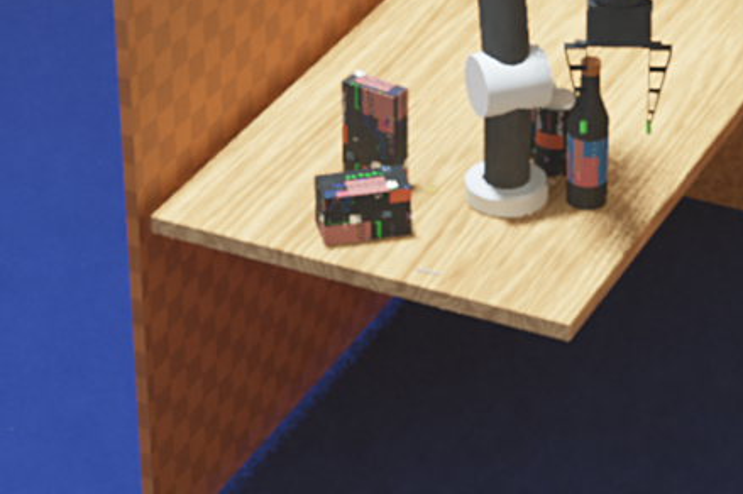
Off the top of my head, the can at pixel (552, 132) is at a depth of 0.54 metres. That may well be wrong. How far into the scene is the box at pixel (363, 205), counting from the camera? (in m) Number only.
4.07
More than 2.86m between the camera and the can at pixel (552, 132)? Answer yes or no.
yes
